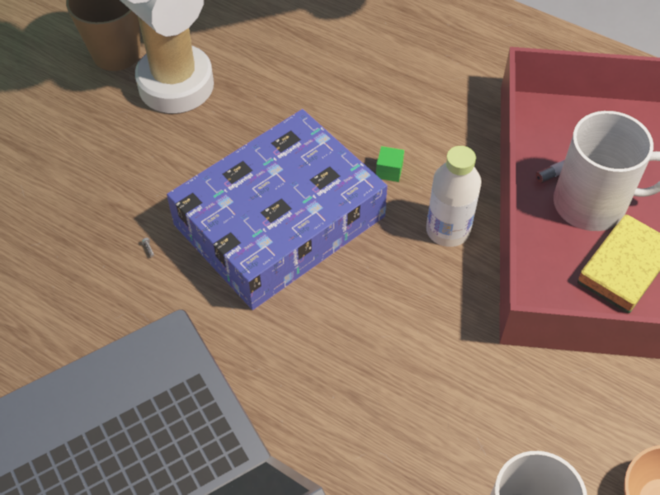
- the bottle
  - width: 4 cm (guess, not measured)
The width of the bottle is 5 cm.
